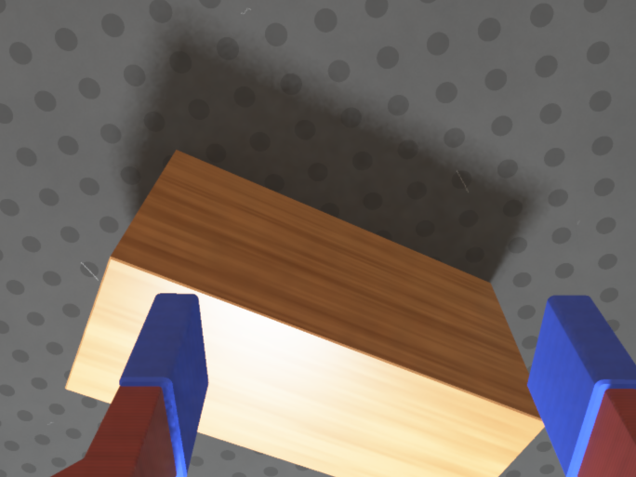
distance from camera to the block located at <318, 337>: 0.173 meters.
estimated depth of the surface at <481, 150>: 0.228 meters.
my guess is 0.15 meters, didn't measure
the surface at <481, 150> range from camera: 0.228 meters.
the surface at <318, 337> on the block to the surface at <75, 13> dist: 0.14 meters.
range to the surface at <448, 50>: 0.21 meters.
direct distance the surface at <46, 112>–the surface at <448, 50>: 0.151 meters.
